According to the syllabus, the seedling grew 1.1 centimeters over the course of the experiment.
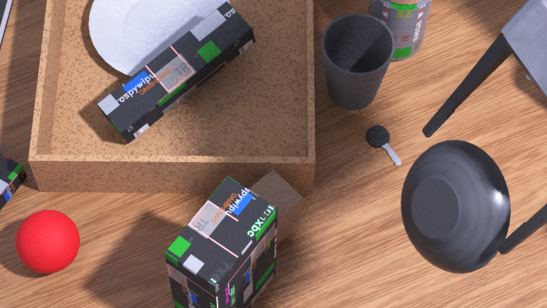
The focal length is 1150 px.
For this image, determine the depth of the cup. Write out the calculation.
True span ~ 8.0 cm
Edges: (321, 46), (385, 74)
Span in pixels = sqrt((385 - 321)**2 + (74 - 46)**2) = 70 px
Distance = focal length * true span / span in pixels = 1150 * 8.0 / 70 = 131.4 cm
